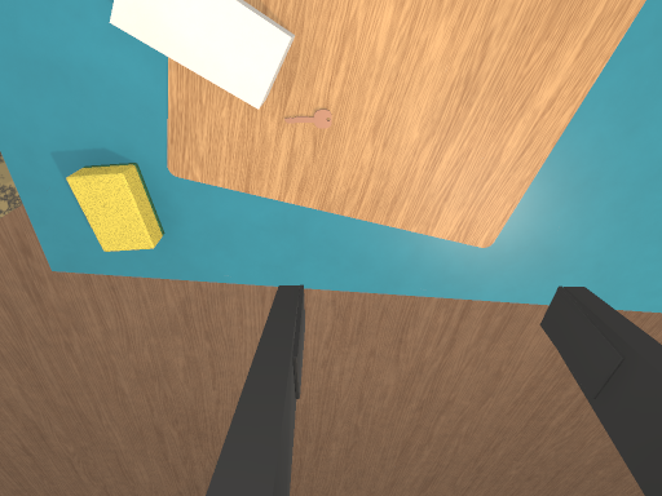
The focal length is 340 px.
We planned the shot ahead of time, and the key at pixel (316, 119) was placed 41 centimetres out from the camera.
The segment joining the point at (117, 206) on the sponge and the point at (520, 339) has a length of 202.2 centimetres.
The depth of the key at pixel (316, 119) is 41 centimetres.
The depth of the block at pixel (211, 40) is 31.9 centimetres.
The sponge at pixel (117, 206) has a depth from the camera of 43 centimetres.
